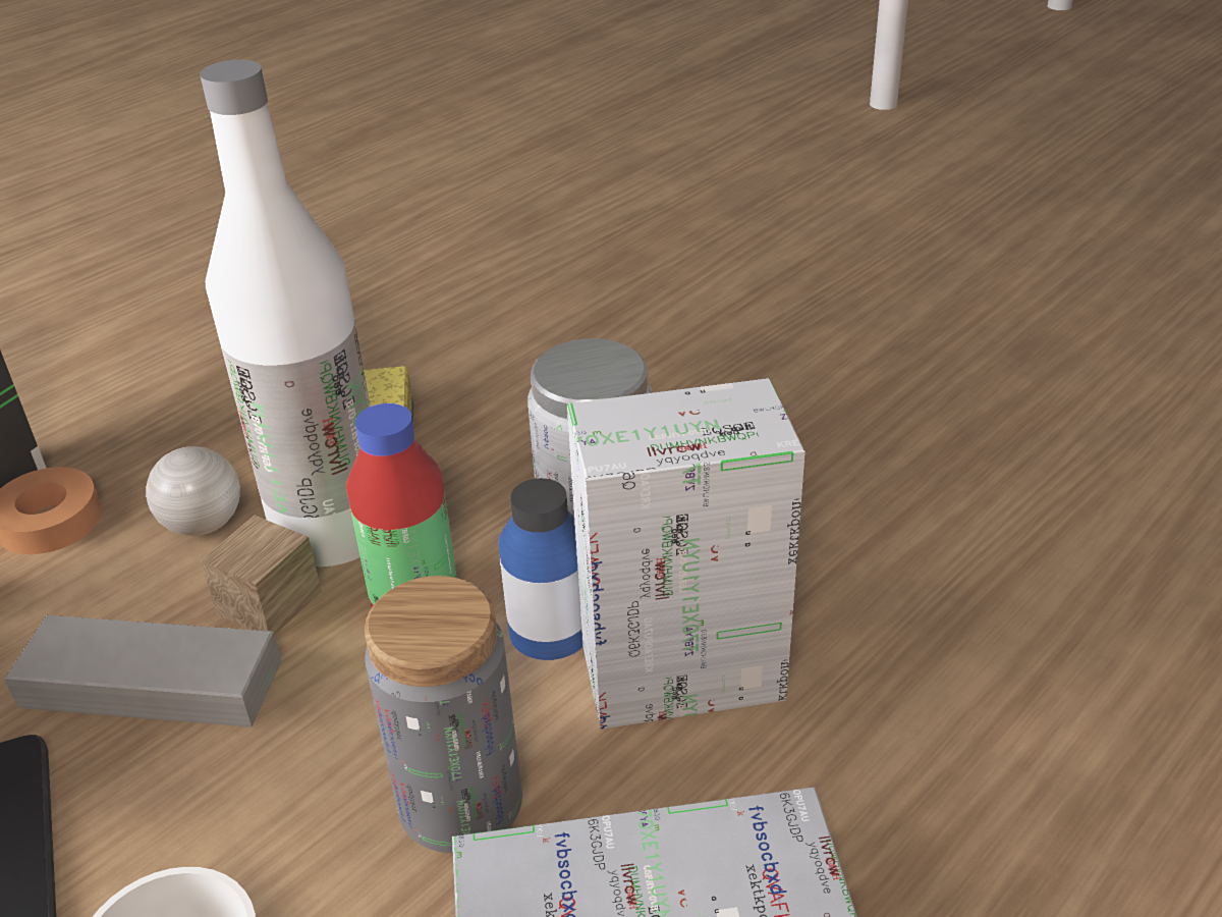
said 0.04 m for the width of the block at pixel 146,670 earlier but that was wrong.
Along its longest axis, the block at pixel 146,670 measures 0.14 m.
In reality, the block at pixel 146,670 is 0.05 m wide.
